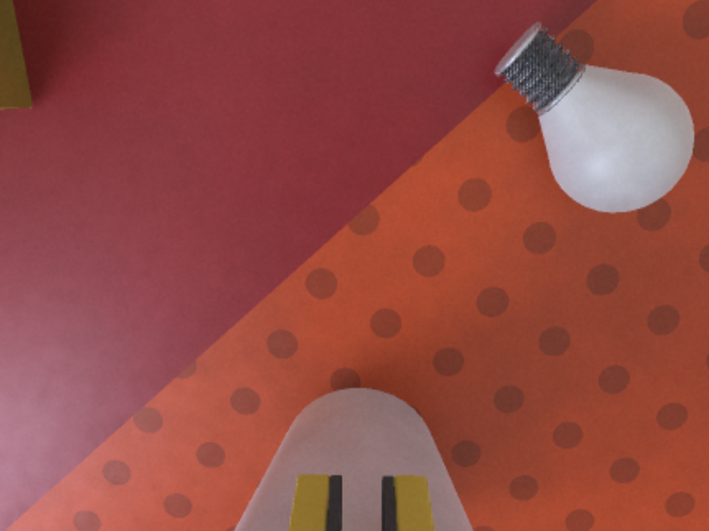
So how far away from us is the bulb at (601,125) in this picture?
Approximately 170 mm.
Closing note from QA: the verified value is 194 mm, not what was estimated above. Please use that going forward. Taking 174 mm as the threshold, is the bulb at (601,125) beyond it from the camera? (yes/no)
Yes
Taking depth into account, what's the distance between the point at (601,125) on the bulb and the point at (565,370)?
Straight line: 99 mm.
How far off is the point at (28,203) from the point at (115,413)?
It comes to 86 mm.
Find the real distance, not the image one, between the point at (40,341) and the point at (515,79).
195 mm
